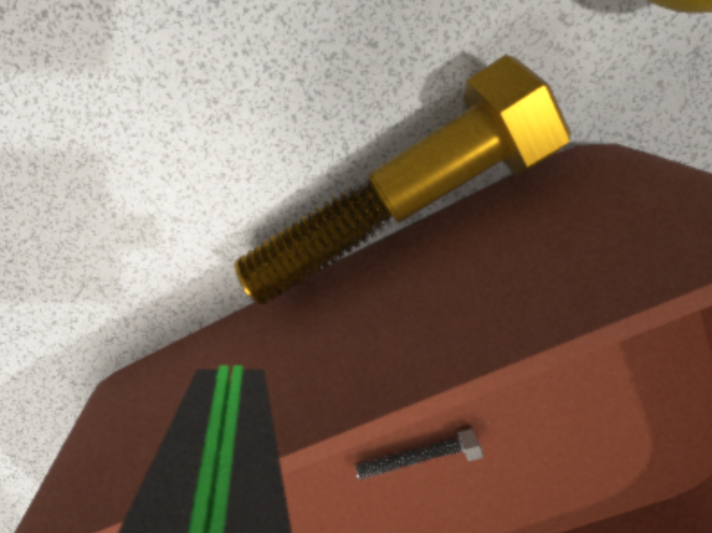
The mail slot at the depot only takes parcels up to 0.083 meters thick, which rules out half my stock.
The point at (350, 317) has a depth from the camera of 0.15 meters.
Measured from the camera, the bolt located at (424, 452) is 0.22 meters away.
